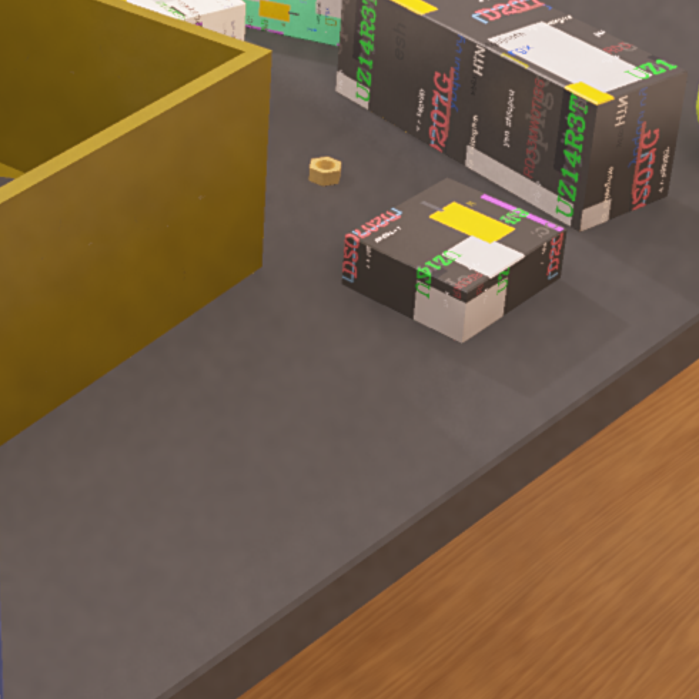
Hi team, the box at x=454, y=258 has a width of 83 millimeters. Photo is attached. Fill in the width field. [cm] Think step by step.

True size ≈ 8.3 cm (from the question)
There's nothing to calculate: the width is 8.3 cm.
